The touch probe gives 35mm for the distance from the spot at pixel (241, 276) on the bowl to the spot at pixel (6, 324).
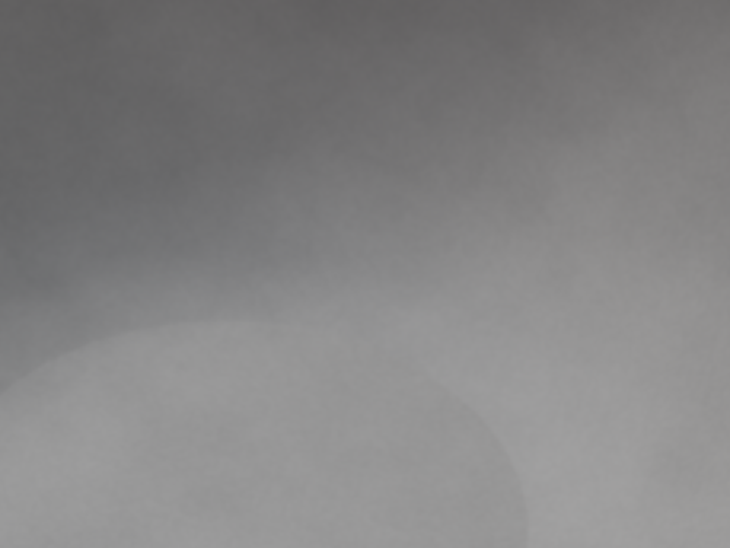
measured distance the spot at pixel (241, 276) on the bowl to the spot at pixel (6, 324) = 35mm
